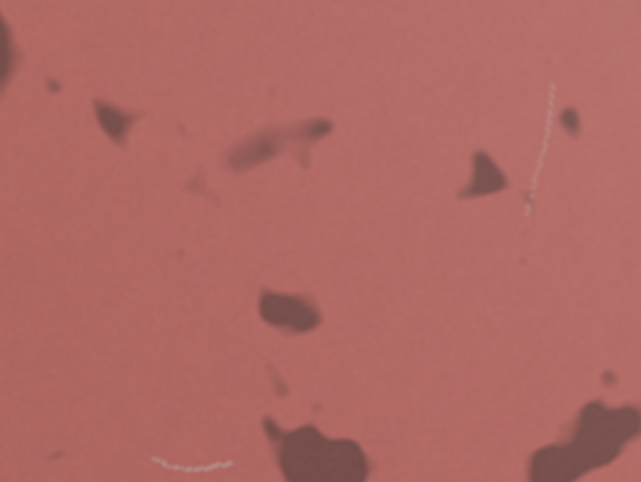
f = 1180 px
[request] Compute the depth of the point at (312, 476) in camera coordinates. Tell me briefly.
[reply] About 116 mm from the camera.
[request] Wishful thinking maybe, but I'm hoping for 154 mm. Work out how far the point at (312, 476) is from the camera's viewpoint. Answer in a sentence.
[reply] It's about 116 mm away.
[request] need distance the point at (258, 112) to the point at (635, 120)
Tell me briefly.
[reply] Around 33 mm.
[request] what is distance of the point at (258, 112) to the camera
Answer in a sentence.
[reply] It's 104 mm away.
